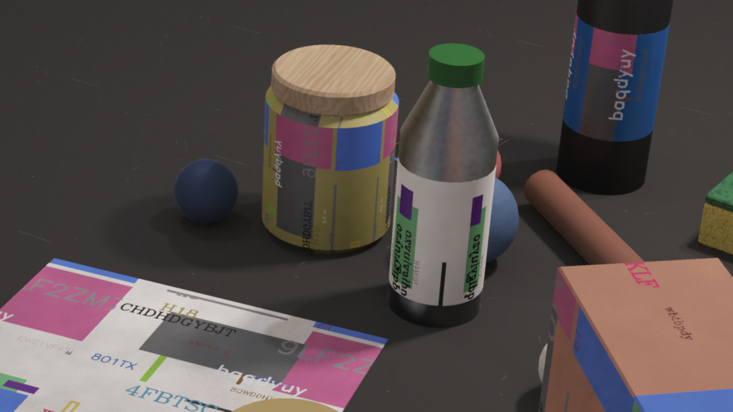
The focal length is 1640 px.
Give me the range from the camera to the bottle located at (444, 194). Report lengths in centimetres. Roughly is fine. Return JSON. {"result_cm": 89}
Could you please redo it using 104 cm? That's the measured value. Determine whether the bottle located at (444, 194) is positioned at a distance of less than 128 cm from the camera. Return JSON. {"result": true}
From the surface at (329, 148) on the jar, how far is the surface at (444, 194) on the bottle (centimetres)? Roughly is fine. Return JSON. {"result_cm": 11}
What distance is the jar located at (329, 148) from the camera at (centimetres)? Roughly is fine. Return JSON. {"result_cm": 112}
